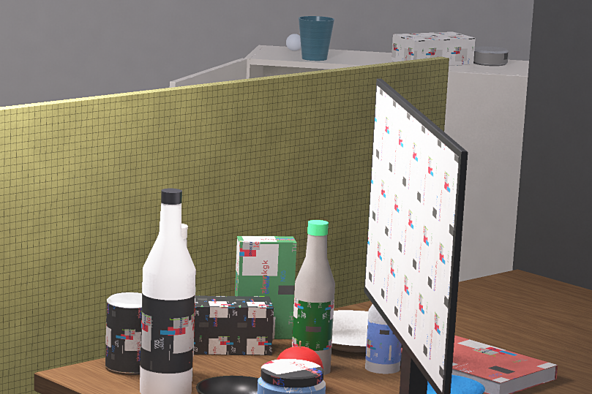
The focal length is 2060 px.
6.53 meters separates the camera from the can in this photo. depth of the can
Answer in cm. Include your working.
Distance from the camera ≈ 653.0 cm (as stated)
So the depth is 653.0 cm.
